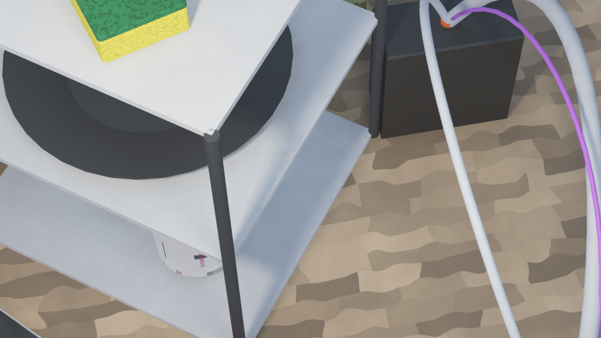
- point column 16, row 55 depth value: 1107mm
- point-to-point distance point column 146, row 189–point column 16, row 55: 167mm
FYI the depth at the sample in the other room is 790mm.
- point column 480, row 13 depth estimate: 1207mm
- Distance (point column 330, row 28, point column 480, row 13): 157mm
